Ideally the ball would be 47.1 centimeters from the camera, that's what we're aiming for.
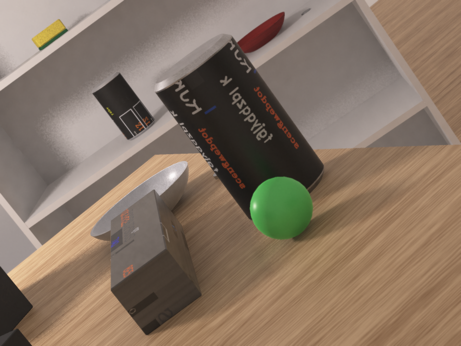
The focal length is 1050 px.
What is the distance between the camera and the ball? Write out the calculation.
Real size ≈ 3.9 cm
Edges: (259, 230), (303, 186)
Apparent size = sqrt((303 - 259)^2 + (230 - 186)^2) = 62 px
Distance from the camera = focal length * real size / apparent size = 1050 * 3.9 / 62 = 66.0 cm
